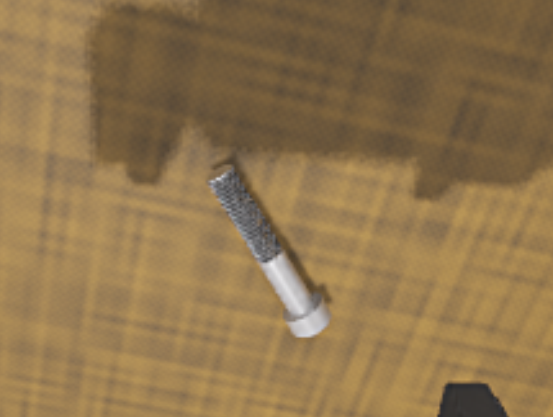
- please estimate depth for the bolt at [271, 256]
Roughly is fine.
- The range from the camera to the bolt at [271, 256] is 7 inches.
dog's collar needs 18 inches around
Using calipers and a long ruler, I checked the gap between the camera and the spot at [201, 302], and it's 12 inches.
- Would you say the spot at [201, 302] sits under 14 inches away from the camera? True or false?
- True
